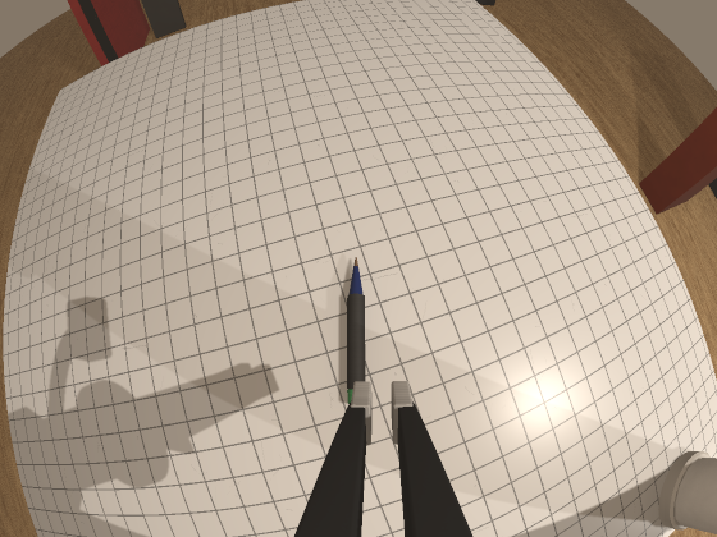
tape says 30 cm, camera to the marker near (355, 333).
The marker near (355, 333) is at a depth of 30 cm.
